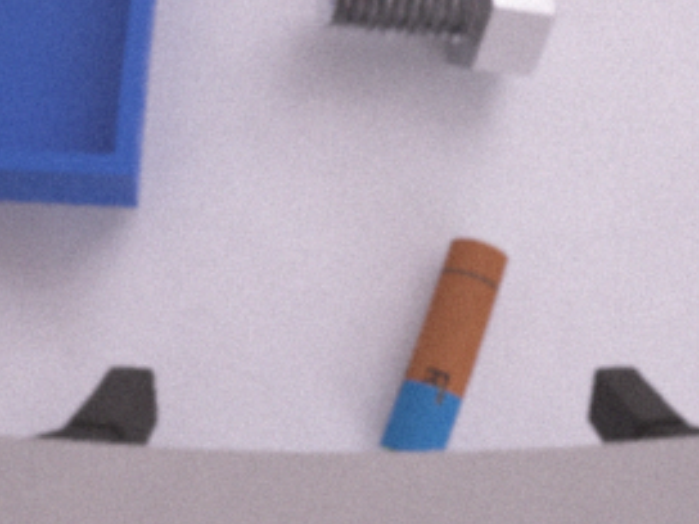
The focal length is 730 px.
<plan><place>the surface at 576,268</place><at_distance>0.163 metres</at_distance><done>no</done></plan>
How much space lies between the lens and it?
about 0.181 metres
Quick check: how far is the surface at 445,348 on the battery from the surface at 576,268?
about 0.049 metres
